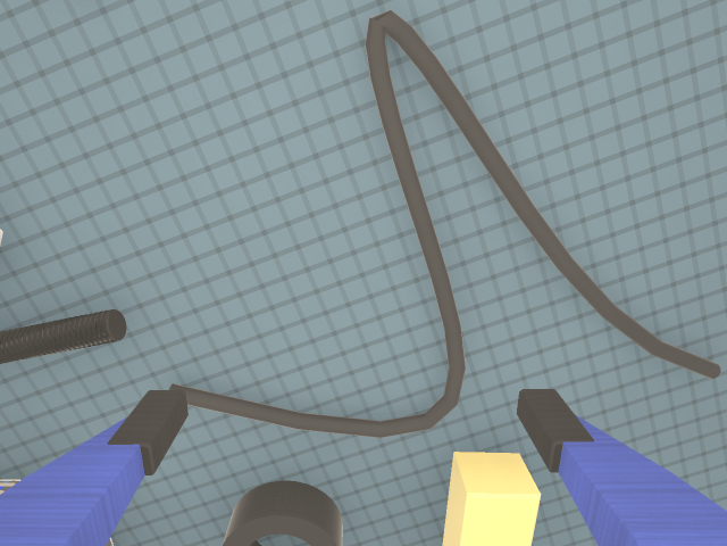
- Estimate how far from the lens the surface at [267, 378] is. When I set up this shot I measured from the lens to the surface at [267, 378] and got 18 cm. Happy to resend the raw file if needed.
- 18 cm
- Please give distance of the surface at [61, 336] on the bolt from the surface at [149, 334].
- ~2.8 cm
